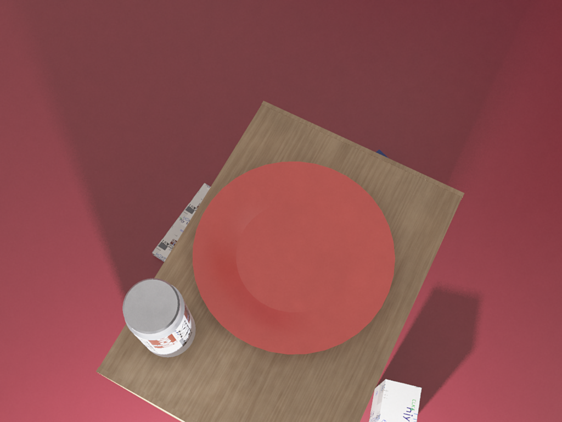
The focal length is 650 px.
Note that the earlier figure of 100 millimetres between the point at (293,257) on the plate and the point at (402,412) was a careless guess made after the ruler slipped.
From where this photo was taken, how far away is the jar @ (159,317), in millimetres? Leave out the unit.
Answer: 651
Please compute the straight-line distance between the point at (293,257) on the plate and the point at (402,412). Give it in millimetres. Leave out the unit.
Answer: 456
